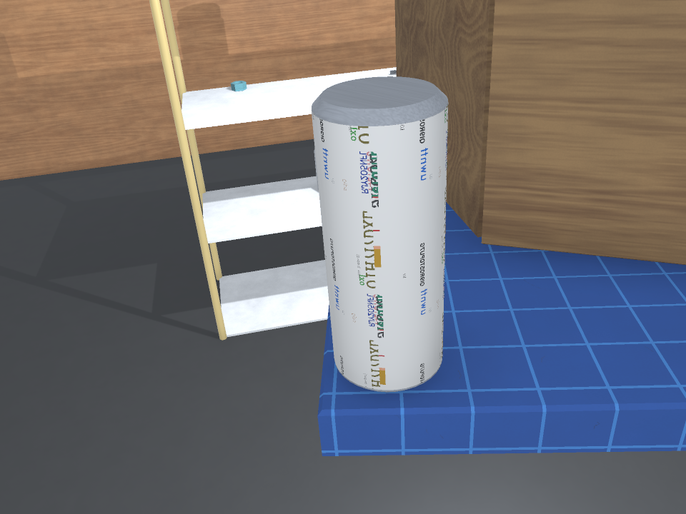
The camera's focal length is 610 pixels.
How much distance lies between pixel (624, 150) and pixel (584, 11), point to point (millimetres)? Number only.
78
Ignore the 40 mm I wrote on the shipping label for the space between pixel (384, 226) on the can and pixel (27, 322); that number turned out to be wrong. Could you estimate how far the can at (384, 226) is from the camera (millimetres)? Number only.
237
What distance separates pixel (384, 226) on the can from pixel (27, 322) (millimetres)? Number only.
1659
